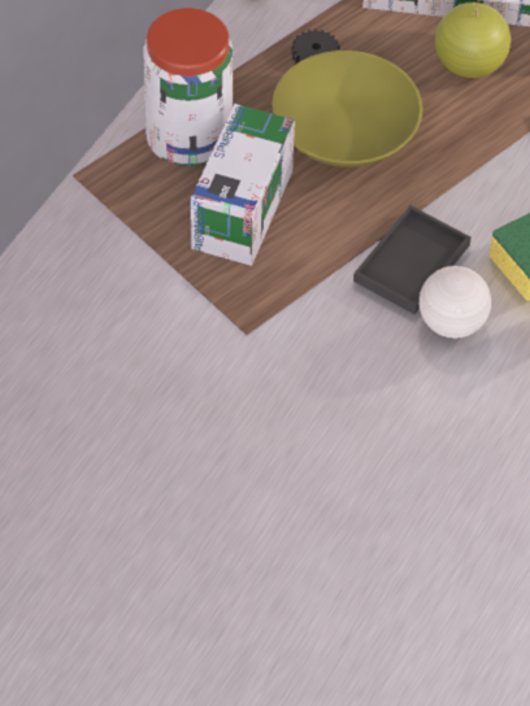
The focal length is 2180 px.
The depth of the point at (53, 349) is 2.03 m.
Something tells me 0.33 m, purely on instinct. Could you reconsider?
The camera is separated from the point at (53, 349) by 2.03 m.
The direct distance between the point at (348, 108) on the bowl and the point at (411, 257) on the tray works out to 0.2 m.
